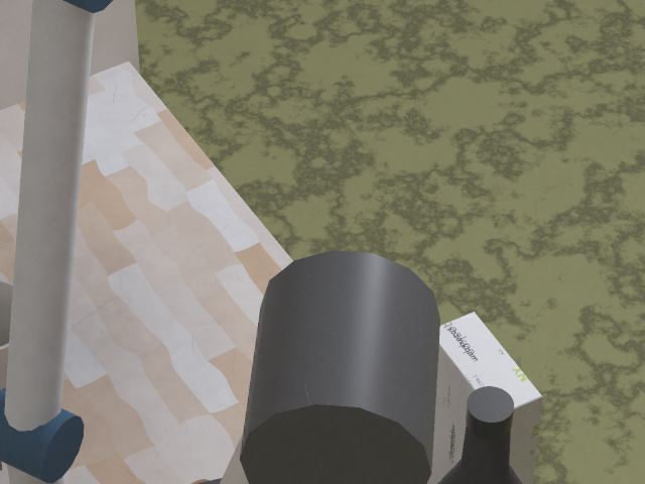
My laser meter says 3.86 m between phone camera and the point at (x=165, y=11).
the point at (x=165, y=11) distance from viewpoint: 3.86 m
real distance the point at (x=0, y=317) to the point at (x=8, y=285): 0.04 m
